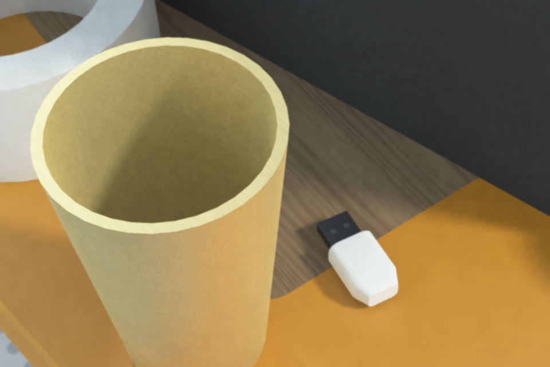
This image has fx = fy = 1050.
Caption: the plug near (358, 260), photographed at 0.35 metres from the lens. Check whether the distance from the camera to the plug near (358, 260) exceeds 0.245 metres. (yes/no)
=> yes
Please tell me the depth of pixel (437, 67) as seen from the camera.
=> Depth: 0.358 metres.
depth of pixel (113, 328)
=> The depth is 0.349 metres.
